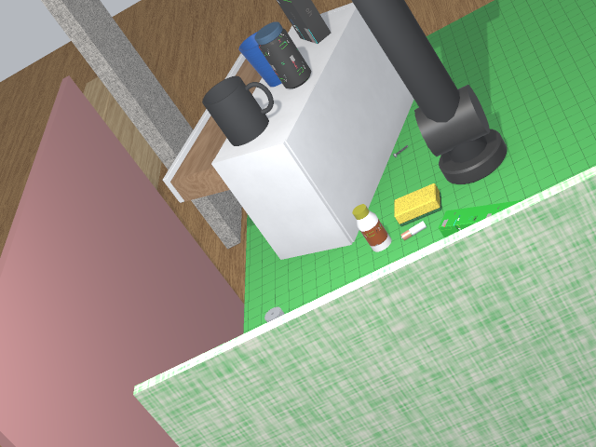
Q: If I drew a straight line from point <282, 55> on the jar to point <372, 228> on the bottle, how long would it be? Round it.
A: 0.4 m.
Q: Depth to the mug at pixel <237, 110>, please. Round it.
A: 2.2 m.
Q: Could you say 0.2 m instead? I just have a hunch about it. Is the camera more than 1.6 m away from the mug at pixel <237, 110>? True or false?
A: True.
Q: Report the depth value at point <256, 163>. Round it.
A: 2.2 m.
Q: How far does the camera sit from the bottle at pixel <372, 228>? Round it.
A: 2.2 m.
